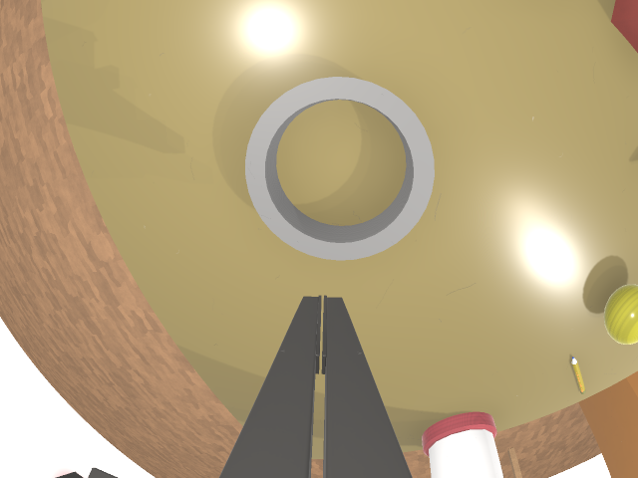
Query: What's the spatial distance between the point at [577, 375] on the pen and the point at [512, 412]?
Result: 0.088 meters
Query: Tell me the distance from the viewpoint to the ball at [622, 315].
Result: 0.151 meters
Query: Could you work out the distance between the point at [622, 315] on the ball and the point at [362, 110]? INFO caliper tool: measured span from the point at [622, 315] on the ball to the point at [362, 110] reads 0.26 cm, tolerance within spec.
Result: About 0.263 meters, going by the photo. Is 0.26 cm a typo?
